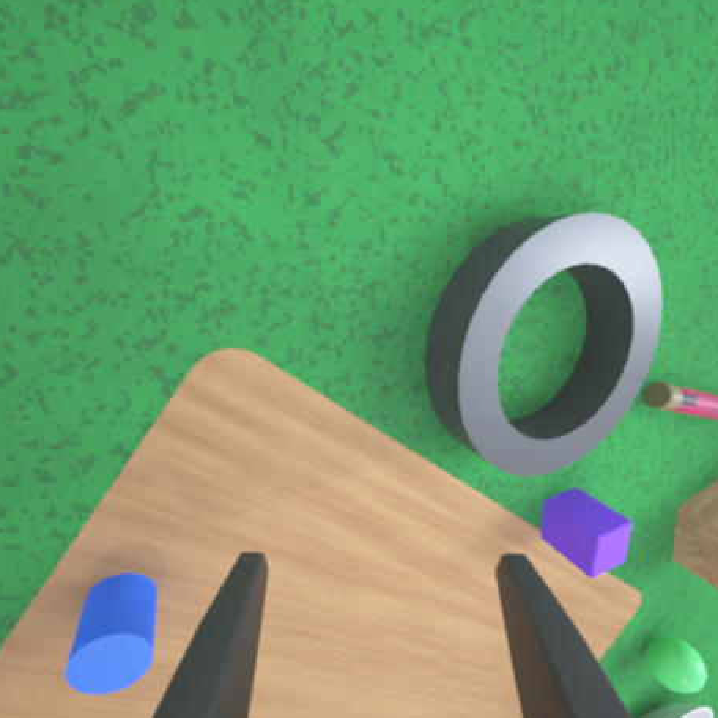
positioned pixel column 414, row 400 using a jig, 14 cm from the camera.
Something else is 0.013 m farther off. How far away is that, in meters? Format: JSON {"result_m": 0.153}
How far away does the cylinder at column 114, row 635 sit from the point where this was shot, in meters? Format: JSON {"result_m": 0.095}
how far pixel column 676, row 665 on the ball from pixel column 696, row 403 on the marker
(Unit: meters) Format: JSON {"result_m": 0.197}
